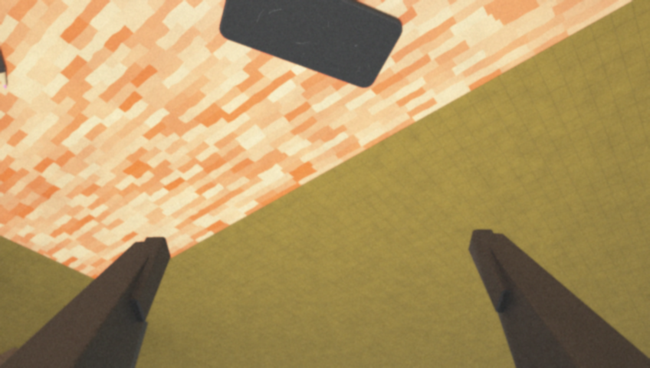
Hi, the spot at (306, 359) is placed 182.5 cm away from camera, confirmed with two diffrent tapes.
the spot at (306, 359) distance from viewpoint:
182.5 cm
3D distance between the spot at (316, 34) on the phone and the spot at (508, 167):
87.7 cm
